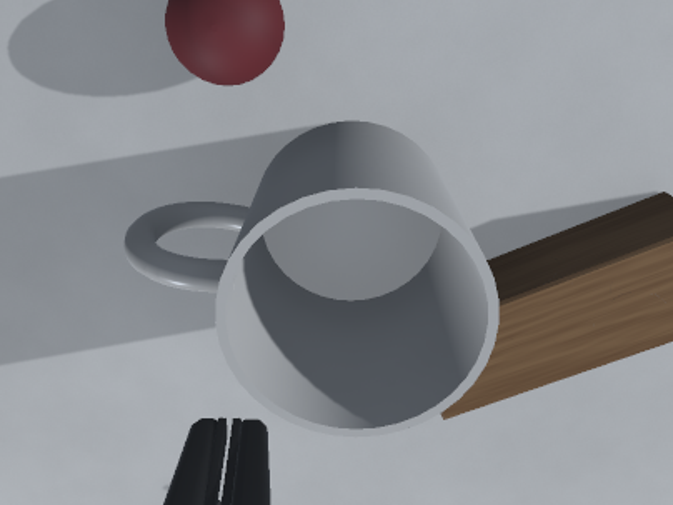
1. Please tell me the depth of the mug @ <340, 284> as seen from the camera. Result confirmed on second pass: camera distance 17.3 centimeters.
17.3 centimeters
